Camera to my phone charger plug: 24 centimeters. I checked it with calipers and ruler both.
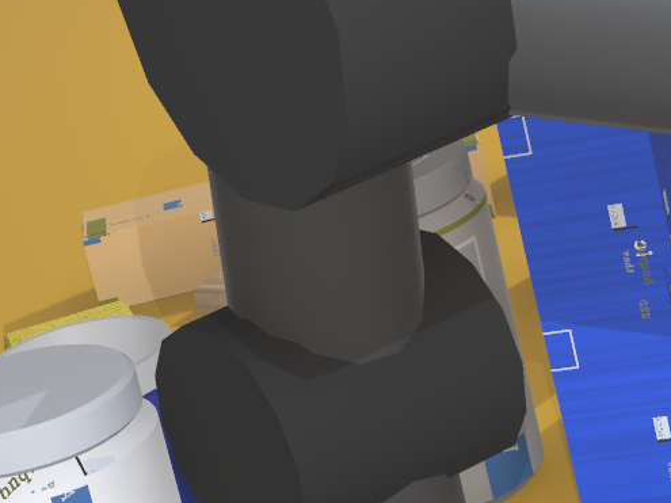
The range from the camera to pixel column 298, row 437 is 97.6 centimeters.
